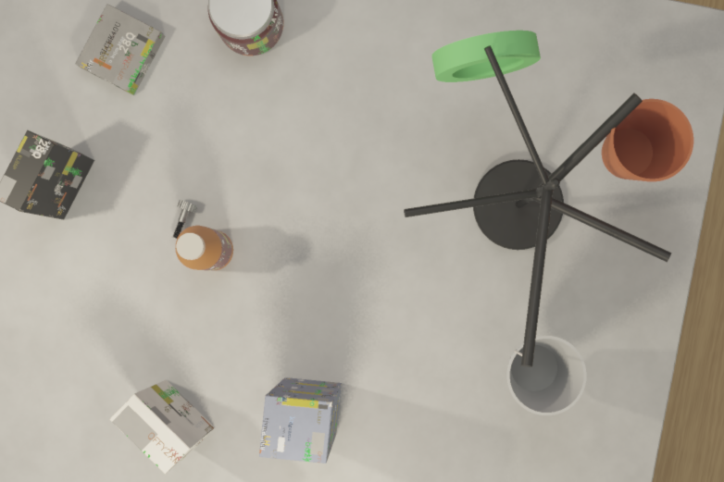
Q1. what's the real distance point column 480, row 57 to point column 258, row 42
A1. 13.7 in

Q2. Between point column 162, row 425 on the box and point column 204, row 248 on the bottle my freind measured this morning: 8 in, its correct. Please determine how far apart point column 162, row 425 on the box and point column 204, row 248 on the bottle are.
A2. 8 in

